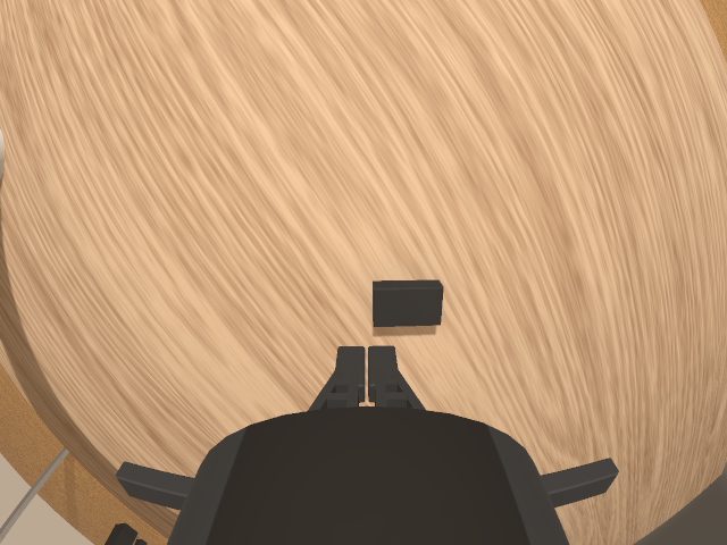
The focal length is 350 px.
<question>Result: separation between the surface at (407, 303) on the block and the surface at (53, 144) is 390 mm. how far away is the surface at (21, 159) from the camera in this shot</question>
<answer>About 242 mm.</answer>
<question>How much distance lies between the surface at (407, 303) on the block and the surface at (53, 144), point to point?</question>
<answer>390 mm.</answer>
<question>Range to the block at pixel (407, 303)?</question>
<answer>About 272 mm.</answer>
